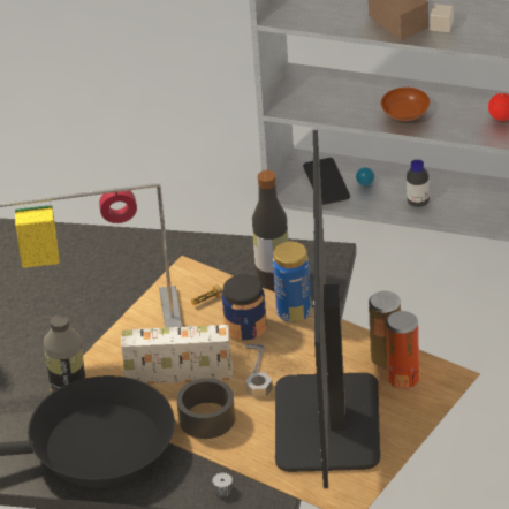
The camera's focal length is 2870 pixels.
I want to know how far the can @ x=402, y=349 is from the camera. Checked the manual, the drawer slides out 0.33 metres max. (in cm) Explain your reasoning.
Real size ~ 5.1 cm
Opposite edges: (387, 350), (418, 349)
Size in pixels = sqrt((418 - 387)**2 + (350 - 349)**2) = 31 px
Depth = focal length * real size / size in pixels = 2870 * 5.1 / 31 = 472.2 cm
